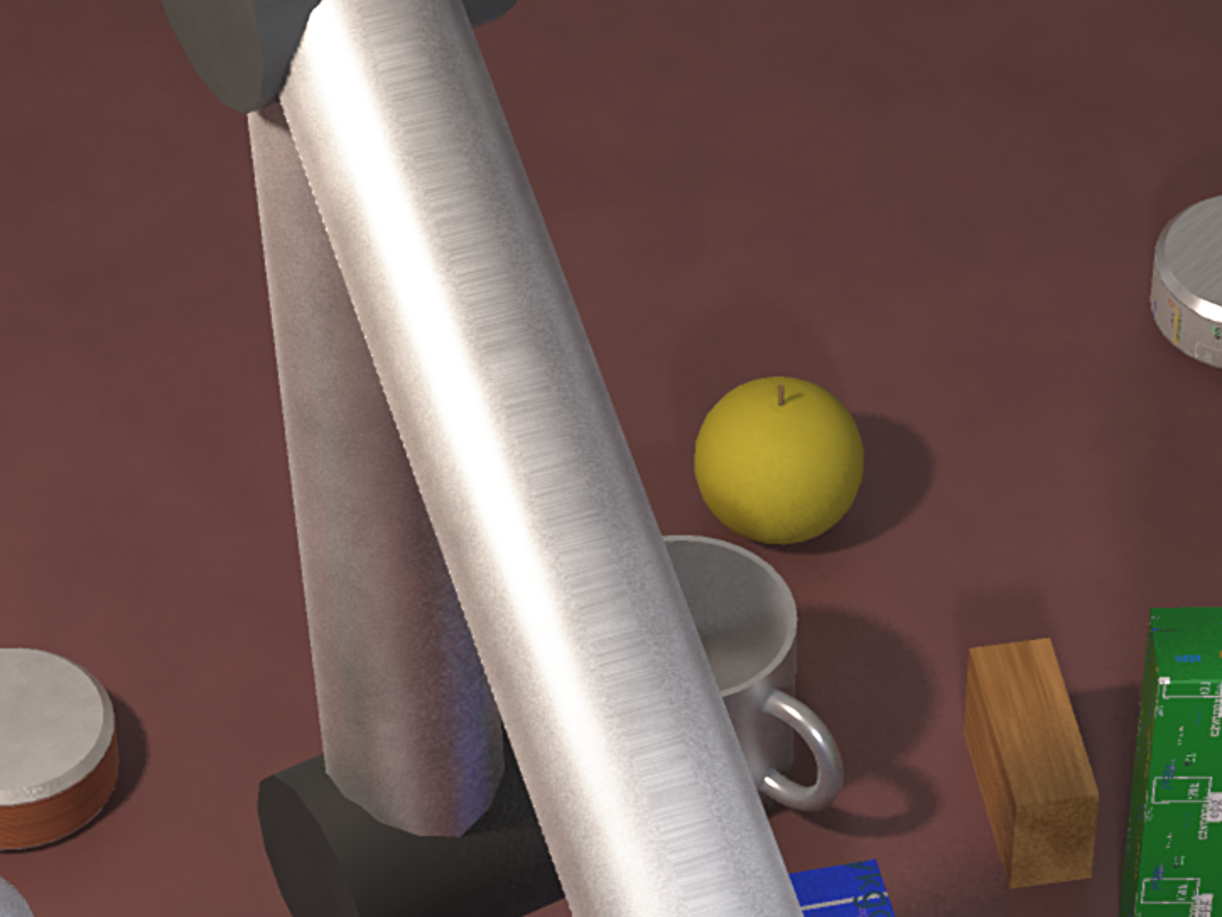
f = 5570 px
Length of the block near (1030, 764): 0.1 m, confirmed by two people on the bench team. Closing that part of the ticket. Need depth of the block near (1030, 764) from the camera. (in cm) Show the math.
Physical span ~ 10.0 cm (as stated)
Edges: (996, 646), (1066, 881)
Span in the image = sqrt((1066 - 996)**2 + (881 - 646)**2) = 245 px
Distance = focal length * physical span / span in the image = 5570 * 10.0 / 245 = 227.3 cm
